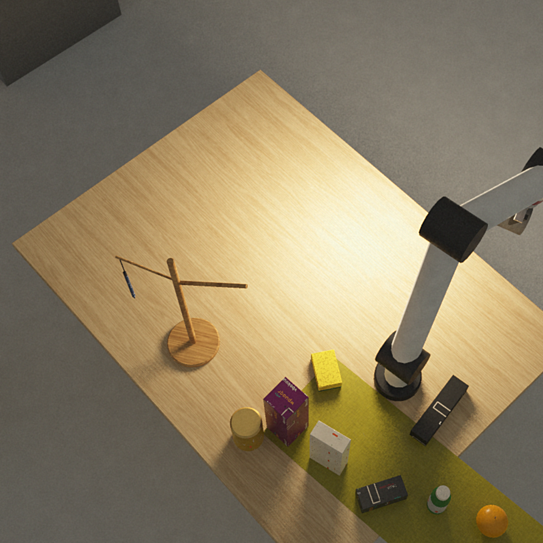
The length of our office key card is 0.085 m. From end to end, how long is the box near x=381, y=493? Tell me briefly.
0.1 m.
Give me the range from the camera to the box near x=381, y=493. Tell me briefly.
2 m, roughly.
